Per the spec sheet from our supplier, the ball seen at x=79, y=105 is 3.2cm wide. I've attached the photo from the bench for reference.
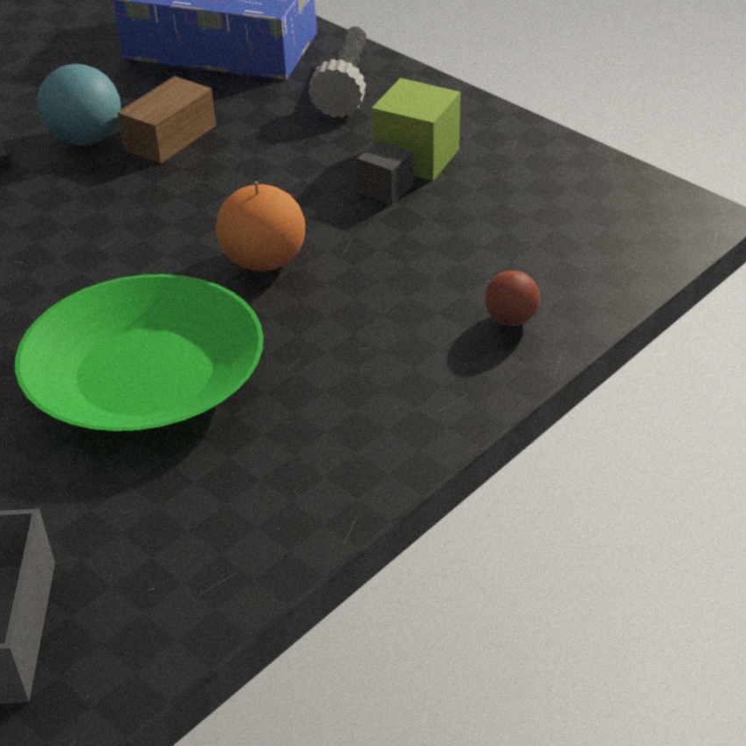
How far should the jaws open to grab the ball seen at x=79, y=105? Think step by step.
Real span = 3.2 cm (from the question)
No estimate is needed, so the answer is 3.2 cm.
